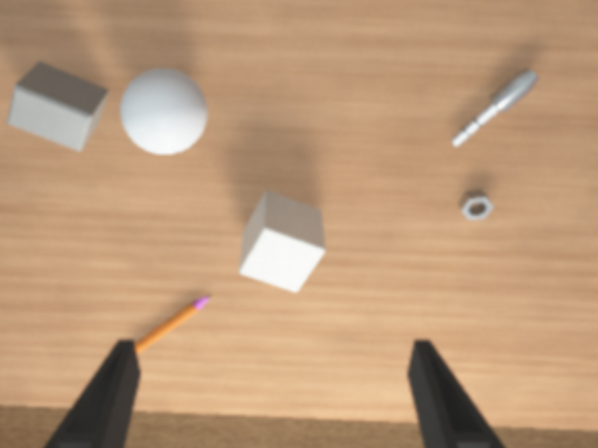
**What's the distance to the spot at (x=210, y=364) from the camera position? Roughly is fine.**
approx. 42 cm

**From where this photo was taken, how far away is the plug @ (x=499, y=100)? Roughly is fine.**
approx. 27 cm

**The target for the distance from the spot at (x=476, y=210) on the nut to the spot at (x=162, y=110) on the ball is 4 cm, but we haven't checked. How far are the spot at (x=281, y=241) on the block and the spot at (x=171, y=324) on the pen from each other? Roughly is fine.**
approx. 14 cm

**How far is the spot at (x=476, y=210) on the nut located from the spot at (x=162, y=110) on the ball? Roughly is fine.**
approx. 20 cm

